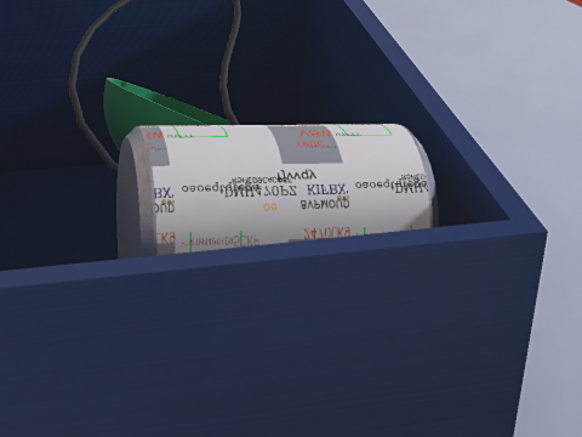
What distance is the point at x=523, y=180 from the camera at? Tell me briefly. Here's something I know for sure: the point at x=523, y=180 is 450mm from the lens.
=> In camera coordinates, the point at x=523, y=180 has a depth of 450mm.
